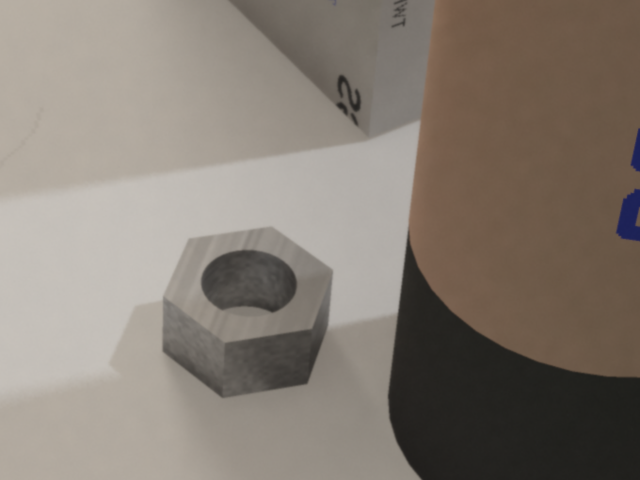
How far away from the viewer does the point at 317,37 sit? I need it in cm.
40.2

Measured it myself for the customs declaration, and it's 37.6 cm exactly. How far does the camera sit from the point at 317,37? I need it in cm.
37.6

